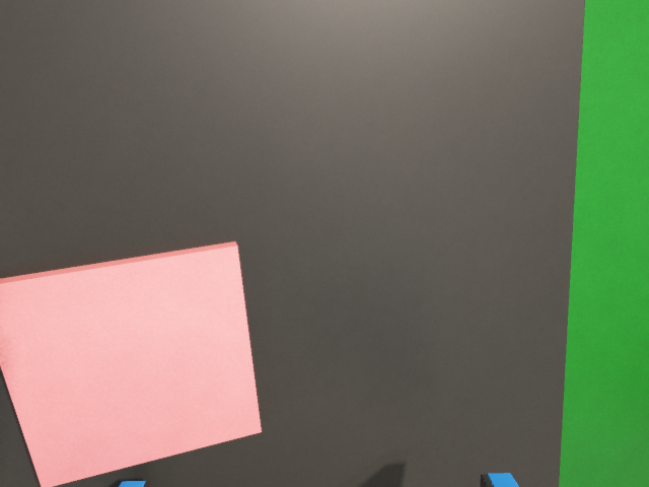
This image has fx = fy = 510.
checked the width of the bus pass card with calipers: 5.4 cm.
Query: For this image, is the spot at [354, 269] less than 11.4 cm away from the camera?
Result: no
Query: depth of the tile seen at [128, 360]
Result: 14 cm
